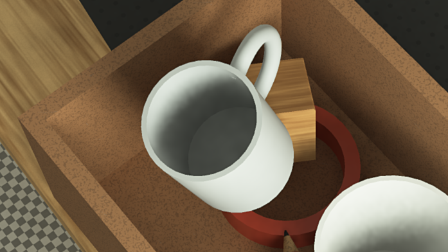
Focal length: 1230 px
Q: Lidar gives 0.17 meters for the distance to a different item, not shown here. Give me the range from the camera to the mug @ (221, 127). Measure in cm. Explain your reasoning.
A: True span ≈ 7.8 cm
Endpoints: (141, 130), (276, 115)
Span in the image = sqrt((276 - 141)^2 + (130 - 115)^2) = 136 px
Depth = focal length * true span / span in the image = 1230 * 7.8 / 136 = 70.5 cm
